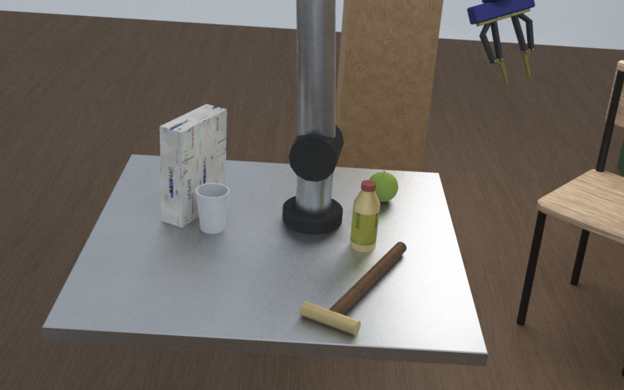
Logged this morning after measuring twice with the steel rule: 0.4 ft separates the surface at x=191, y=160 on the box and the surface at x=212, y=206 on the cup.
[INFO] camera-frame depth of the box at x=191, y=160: 6.7 ft.
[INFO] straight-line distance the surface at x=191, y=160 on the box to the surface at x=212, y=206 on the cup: 0.4 ft.
